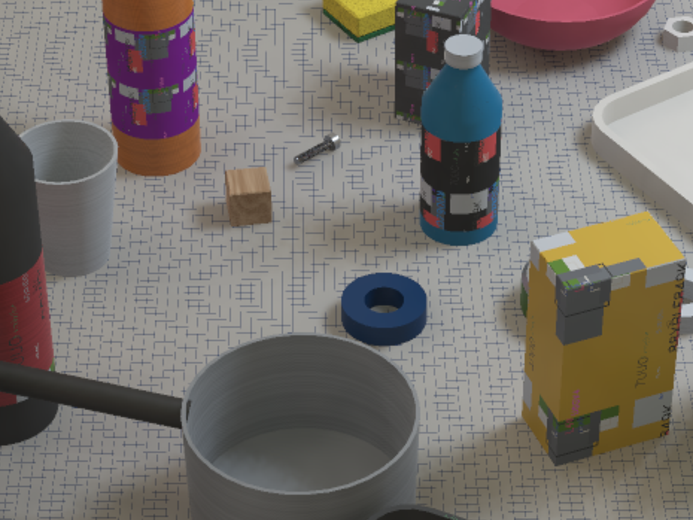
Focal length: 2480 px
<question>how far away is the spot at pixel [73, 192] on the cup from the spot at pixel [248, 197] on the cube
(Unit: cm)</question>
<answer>approx 17 cm</answer>
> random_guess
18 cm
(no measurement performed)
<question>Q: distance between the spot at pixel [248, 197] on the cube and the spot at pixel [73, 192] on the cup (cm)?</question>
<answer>I get 17 cm.</answer>
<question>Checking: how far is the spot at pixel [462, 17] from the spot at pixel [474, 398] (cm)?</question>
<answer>Straight line: 37 cm.</answer>
